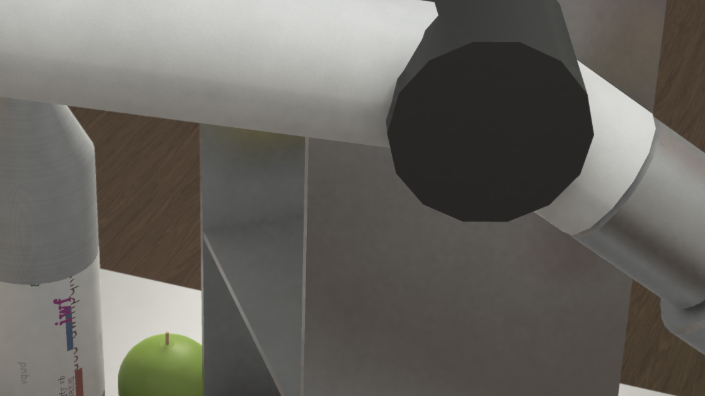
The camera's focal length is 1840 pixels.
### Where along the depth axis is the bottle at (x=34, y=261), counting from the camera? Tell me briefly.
That's 122.8 cm.

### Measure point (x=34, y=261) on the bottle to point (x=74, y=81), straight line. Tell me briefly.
Roughly 50.3 cm in a straight line.

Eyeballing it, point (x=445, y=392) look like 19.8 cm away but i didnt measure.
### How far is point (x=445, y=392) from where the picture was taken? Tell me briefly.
Maybe 101.8 cm.

